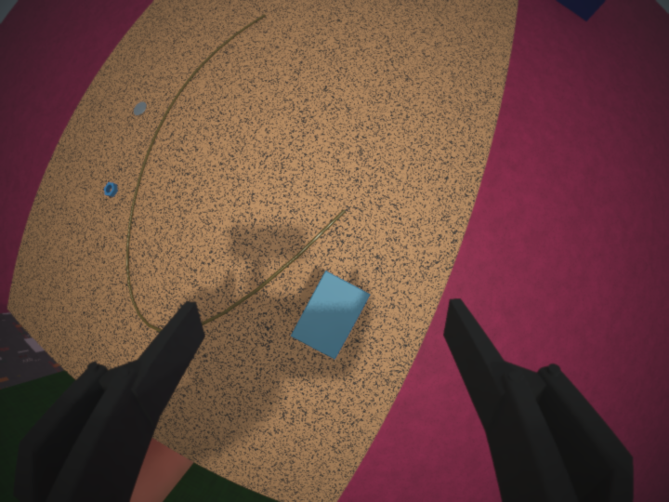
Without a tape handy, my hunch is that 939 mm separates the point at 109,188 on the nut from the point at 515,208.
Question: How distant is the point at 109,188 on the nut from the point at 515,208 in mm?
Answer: ~1298 mm

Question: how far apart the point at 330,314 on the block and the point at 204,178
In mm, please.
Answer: ~200 mm

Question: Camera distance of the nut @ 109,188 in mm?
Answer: ~307 mm

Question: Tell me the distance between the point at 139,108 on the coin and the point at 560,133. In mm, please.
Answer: ~1623 mm

